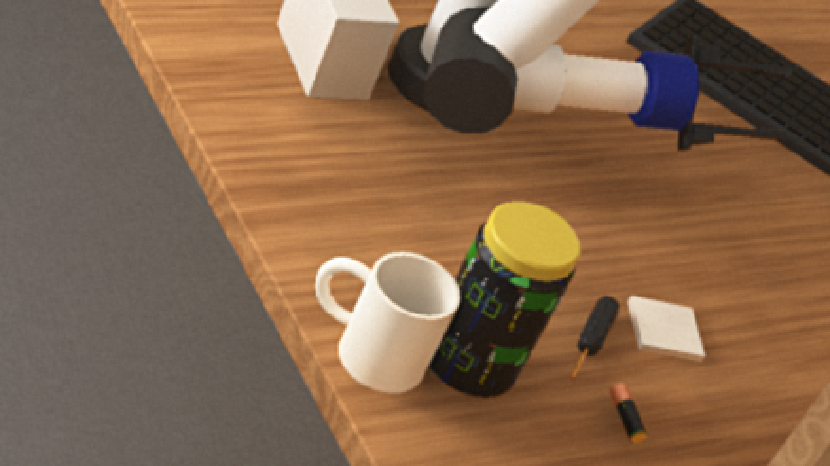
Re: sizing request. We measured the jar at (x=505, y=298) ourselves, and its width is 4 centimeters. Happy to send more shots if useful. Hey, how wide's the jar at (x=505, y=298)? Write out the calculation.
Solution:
True span ≈ 4.0 cm (from the question)
Answer: 4.0 cm
